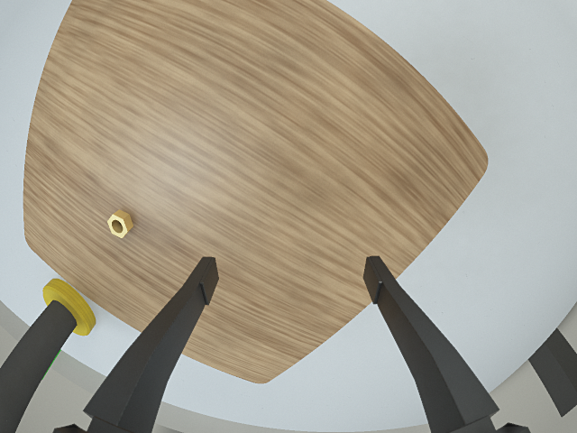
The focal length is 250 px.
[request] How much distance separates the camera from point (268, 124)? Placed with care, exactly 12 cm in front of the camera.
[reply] 12 cm
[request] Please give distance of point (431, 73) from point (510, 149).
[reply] 8.4 cm
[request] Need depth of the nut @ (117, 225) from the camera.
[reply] 14.2 cm
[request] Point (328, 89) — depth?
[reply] 11.2 cm
